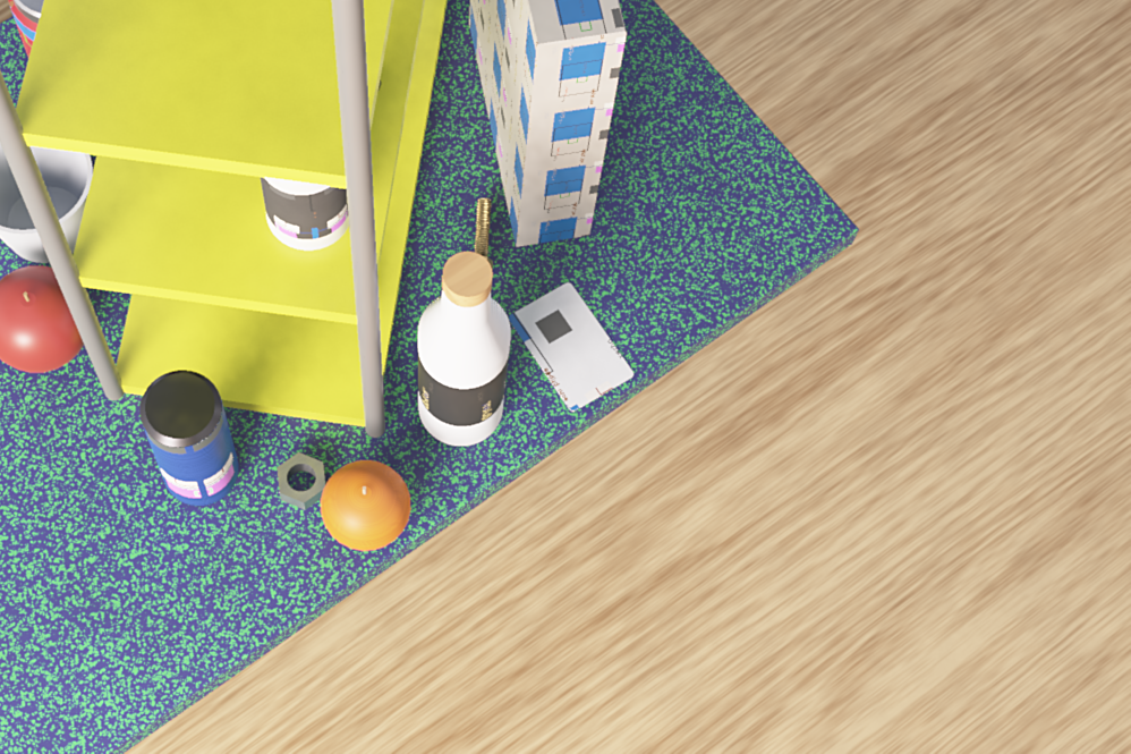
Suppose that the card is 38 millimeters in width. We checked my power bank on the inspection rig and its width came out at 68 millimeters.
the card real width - 38 millimeters
